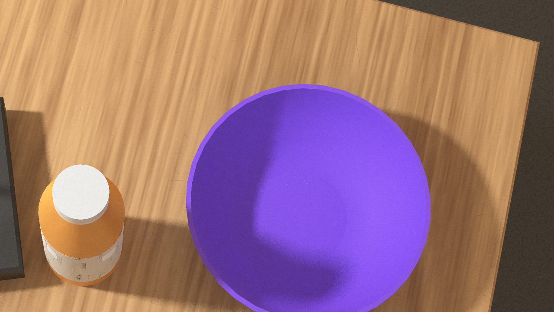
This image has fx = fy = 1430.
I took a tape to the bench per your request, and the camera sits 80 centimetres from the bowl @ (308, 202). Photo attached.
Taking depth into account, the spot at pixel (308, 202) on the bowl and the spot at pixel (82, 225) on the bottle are 17 centimetres apart.
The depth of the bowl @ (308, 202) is 80 centimetres.
